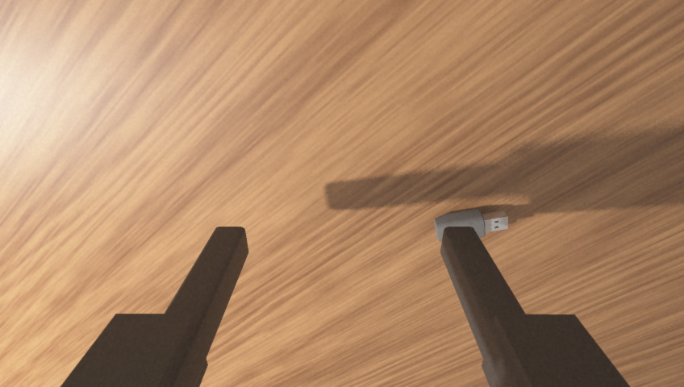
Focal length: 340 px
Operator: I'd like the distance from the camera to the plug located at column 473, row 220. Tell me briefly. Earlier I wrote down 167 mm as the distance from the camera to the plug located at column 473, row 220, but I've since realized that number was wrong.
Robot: 174 mm, roughly.
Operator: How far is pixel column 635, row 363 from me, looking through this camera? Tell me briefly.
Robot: Estimated at 246 mm.
